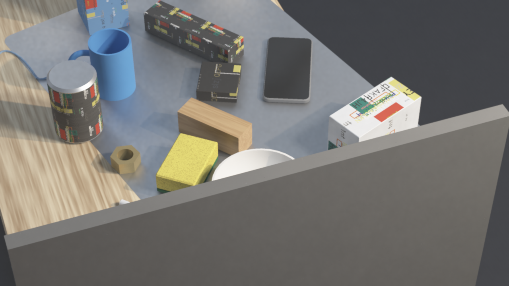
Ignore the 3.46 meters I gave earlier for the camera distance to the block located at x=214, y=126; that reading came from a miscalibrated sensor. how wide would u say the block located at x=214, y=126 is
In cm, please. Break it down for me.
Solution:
Distance ≈ 170.4 cm
Endpoints: (209, 139), (221, 110)
Size in the image = √((221 - 209)² + (139 - 110)²) = 31 px
Focal length ≈ 1130 px
Actual size = distance · size in the image / focal length = 170.4 · 31 / 1130 = 4.7 cm
